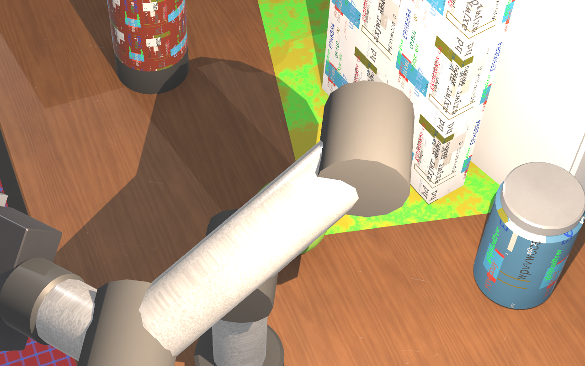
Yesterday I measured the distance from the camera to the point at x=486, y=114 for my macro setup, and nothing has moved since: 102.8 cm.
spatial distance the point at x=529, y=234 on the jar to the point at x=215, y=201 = 31.3 cm.
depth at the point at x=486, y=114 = 102.8 cm.
